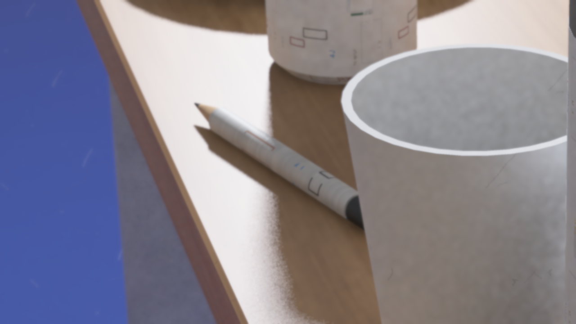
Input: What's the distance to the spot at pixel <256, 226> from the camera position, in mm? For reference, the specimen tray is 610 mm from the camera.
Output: about 895 mm
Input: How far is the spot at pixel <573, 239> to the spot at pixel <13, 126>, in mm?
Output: about 2551 mm
